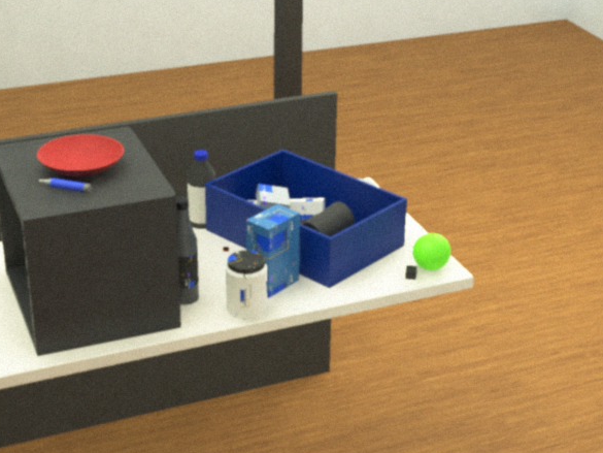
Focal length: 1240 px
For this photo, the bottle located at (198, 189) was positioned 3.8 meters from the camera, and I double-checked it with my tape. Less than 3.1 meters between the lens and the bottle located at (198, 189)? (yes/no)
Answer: no
